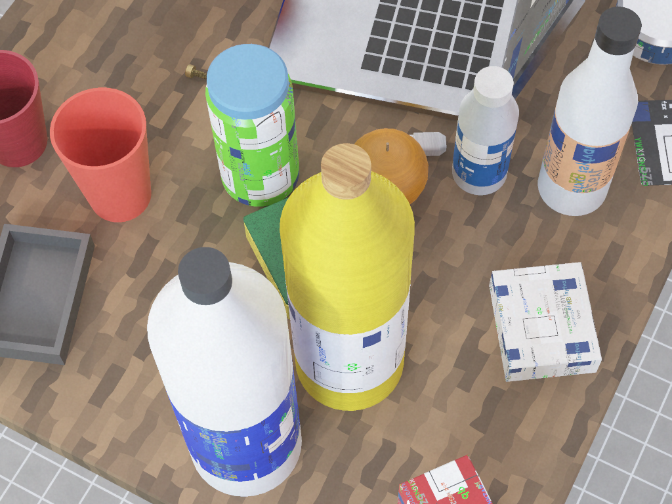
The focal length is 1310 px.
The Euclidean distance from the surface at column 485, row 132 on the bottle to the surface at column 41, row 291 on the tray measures 38.9 centimeters.
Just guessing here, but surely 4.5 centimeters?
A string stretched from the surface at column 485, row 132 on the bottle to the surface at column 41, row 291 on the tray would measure 38.9 centimeters.
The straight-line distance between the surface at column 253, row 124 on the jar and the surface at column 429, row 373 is 24.5 centimeters.
